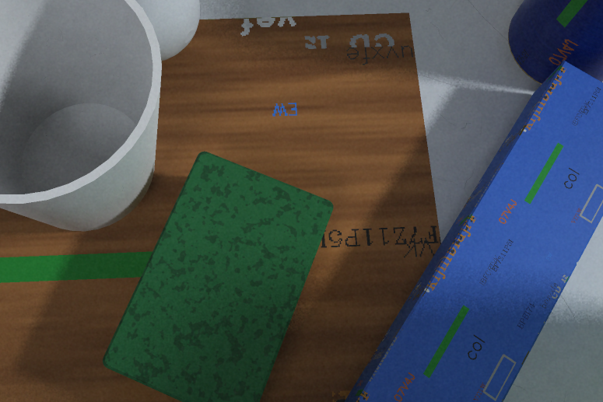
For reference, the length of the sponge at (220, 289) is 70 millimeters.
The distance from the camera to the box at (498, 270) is 219 millimeters.
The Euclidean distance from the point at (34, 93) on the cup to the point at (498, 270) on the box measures 161 millimeters.
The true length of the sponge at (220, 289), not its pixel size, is 70 millimeters.
